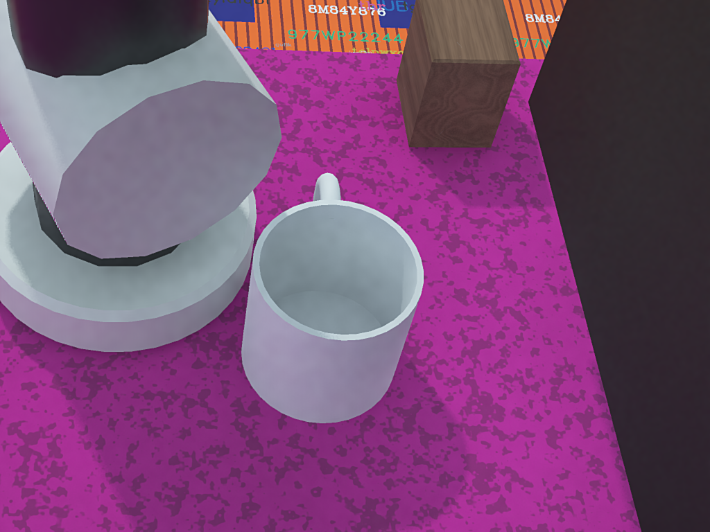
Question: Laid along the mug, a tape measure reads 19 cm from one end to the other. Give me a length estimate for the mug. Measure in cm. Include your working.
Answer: Physical size = 19.0 cm (from the question)
There's nothing to calculate: the length is 19.0 cm.
